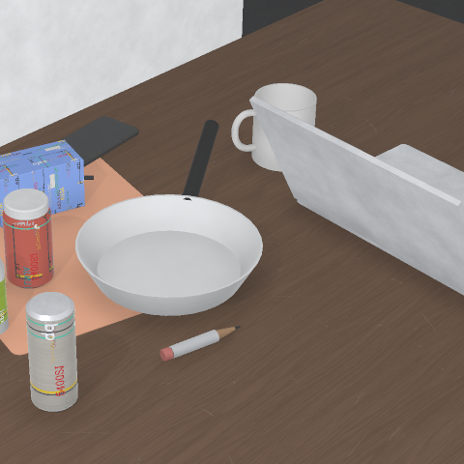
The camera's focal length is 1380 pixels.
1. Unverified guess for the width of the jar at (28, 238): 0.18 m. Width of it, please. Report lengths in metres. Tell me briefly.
0.06 m
